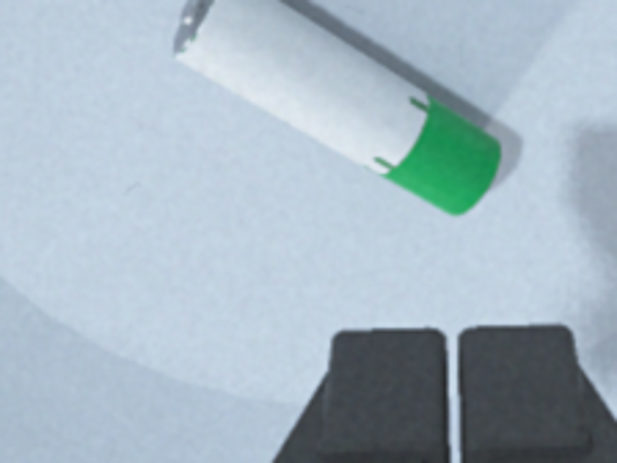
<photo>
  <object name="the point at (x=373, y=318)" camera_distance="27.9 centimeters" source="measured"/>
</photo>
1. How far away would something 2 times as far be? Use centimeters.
55.8 centimeters.
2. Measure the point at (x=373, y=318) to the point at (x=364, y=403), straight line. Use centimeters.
14.9 centimeters.
